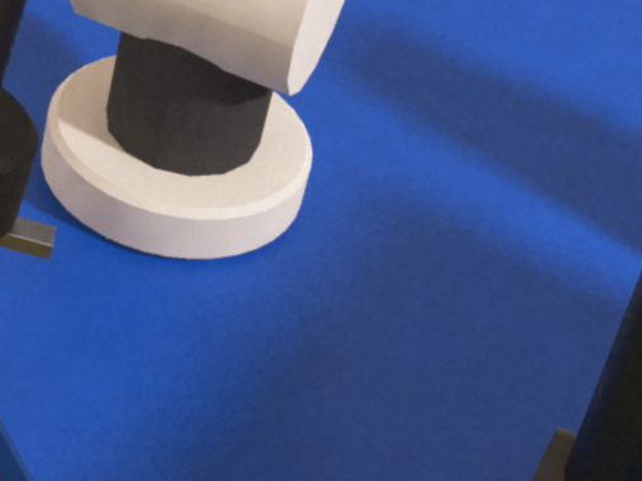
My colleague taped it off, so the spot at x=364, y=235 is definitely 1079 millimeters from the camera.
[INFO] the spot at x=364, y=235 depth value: 1079 millimeters
